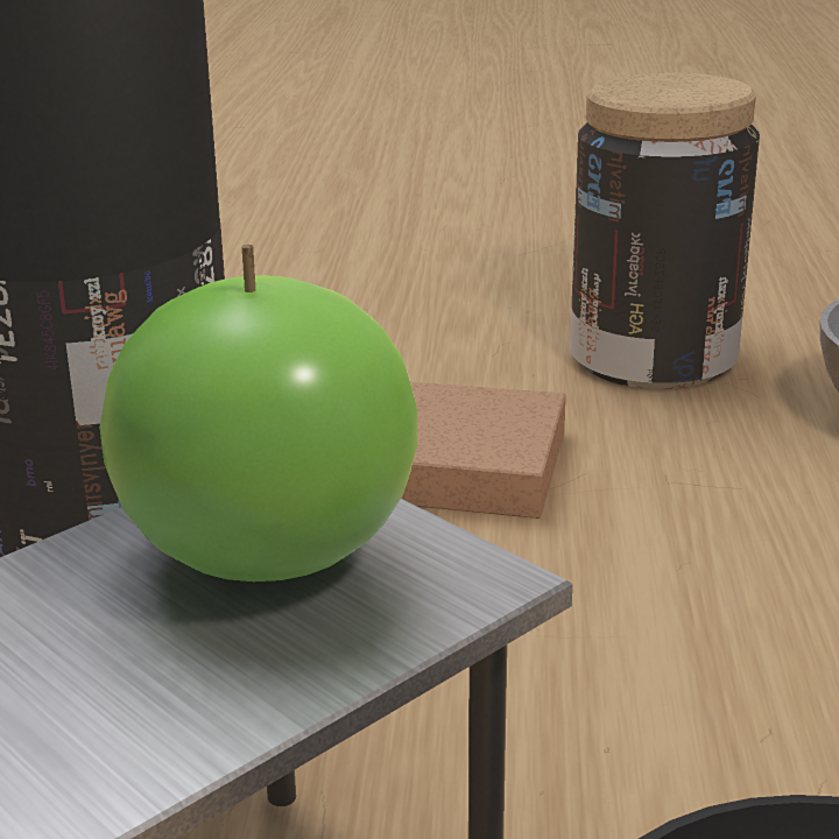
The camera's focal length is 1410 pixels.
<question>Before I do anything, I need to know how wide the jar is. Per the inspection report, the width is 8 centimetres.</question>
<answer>8 centimetres</answer>
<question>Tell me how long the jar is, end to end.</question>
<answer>15 centimetres</answer>
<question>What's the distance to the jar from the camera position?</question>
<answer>64 centimetres</answer>
